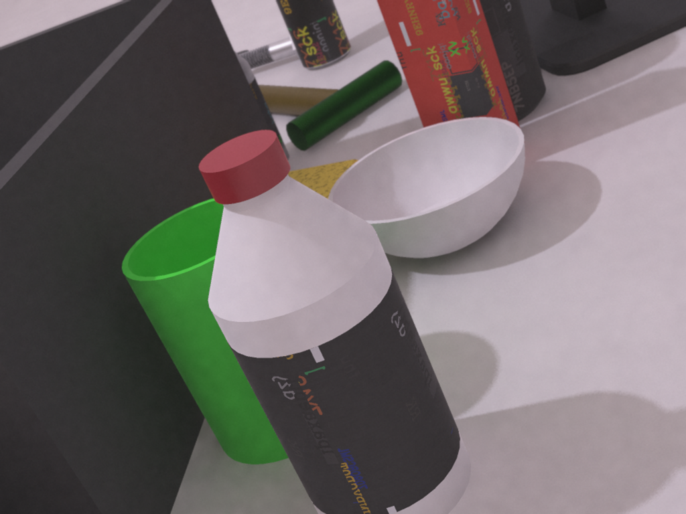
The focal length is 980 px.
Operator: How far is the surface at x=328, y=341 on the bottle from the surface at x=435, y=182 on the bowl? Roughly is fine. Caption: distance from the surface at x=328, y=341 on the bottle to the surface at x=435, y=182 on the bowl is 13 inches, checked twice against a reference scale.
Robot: 13 inches
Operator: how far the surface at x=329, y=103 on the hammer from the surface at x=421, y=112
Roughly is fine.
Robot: 8 inches
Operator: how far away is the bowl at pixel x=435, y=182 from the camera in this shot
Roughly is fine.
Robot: 27 inches
